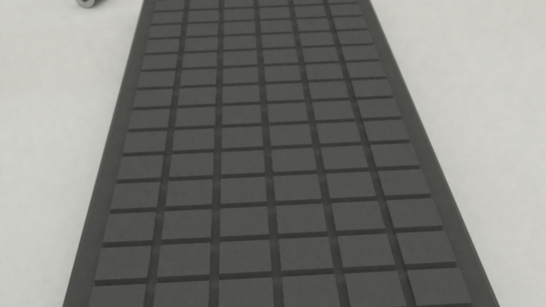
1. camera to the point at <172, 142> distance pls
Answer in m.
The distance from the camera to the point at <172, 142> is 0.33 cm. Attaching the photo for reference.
That 0.33 cm doesn't fit this picture. I'd estimate 0.325 m.
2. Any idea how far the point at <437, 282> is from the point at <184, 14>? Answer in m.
0.253 m
